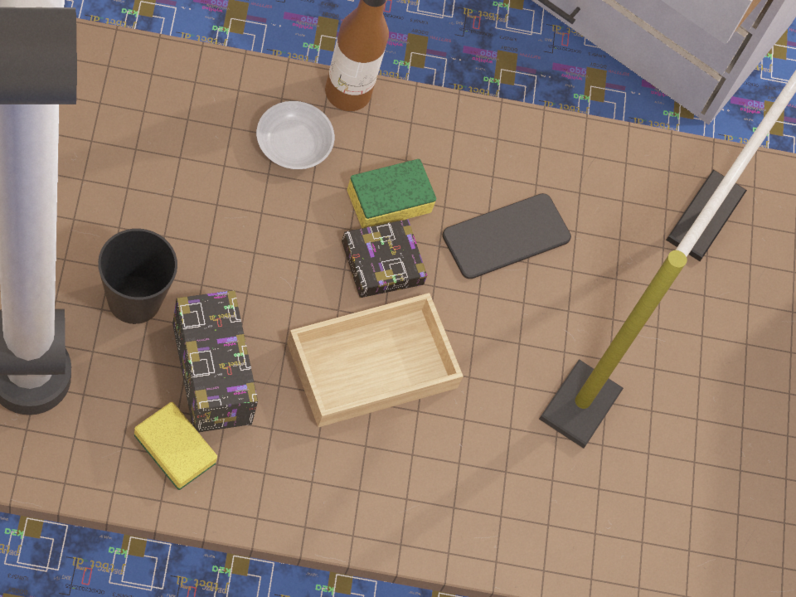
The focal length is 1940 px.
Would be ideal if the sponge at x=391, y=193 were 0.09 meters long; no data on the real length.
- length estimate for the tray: 0.19 meters
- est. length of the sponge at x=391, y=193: 0.1 meters
